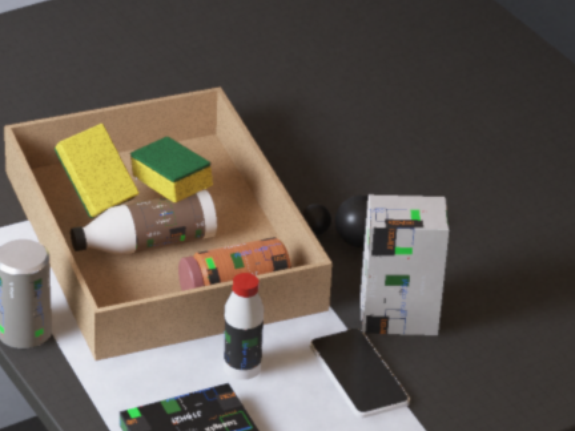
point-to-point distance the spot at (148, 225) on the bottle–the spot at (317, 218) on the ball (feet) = 0.7
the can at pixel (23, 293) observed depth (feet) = 8.4
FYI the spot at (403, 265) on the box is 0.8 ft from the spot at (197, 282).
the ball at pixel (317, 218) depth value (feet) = 8.9
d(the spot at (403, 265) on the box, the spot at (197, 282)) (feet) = 0.8
